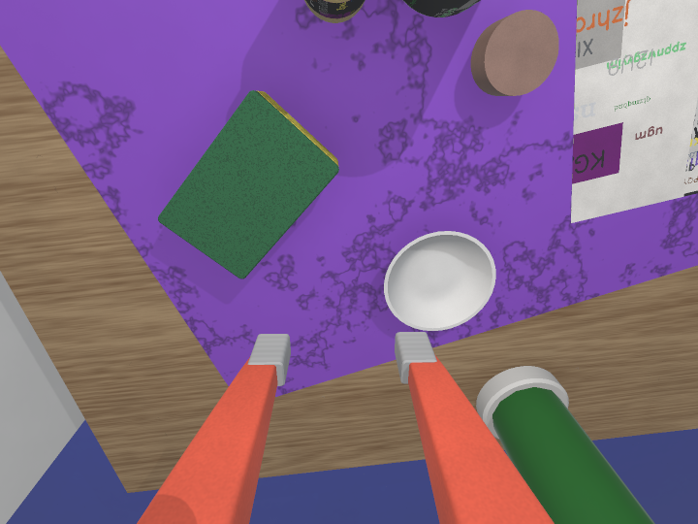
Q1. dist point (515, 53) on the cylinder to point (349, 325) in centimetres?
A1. 24.5

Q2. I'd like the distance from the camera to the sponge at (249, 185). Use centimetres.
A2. 24.1

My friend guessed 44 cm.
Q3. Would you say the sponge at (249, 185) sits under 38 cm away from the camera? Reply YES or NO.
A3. YES

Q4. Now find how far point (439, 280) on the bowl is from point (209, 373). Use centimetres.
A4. 24

